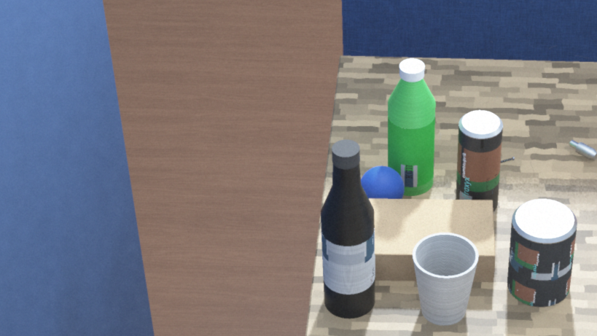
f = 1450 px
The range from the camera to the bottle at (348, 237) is 5 feet.
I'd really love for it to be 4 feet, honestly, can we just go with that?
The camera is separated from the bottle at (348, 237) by 5 feet.
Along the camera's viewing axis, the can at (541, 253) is 5 feet out.
